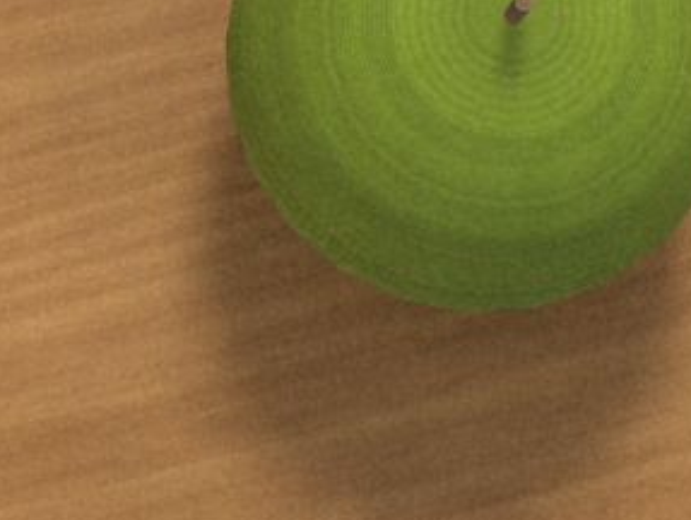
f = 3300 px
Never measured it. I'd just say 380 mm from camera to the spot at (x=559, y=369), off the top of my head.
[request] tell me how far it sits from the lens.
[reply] roughly 479 mm
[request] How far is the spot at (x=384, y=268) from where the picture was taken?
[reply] roughly 437 mm
